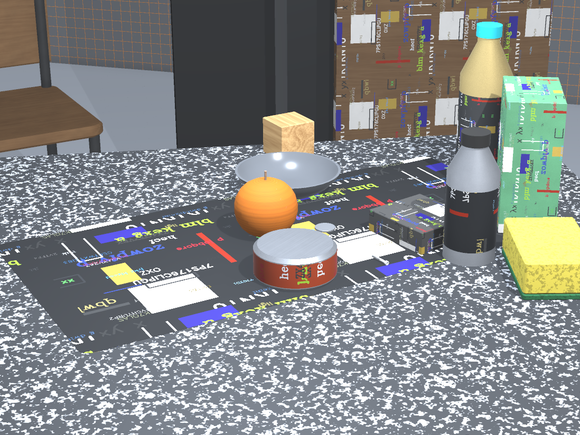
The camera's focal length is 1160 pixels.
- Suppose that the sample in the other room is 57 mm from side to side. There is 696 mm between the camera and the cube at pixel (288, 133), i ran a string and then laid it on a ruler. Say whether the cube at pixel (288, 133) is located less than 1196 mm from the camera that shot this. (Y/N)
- Y
